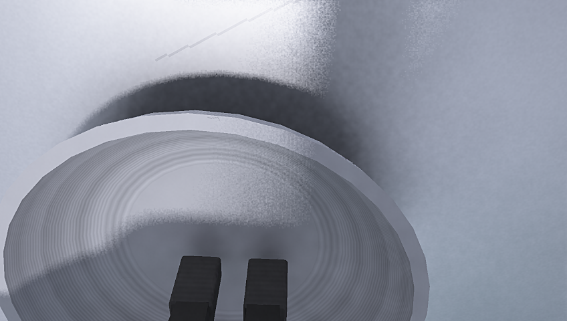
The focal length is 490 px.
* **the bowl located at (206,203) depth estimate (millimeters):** 112
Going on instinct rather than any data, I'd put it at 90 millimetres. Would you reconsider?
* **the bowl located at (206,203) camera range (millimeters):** 112
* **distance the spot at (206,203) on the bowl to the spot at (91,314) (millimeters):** 41
